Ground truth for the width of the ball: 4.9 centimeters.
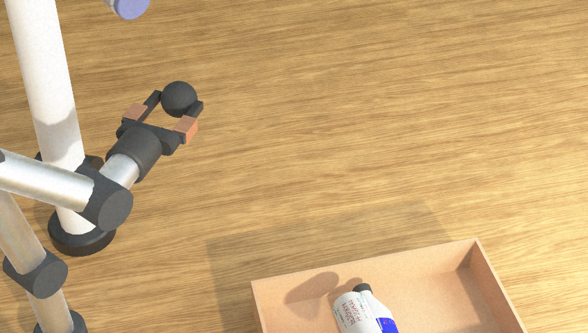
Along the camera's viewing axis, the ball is 116.9 centimeters out.
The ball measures 4.9 centimeters across.
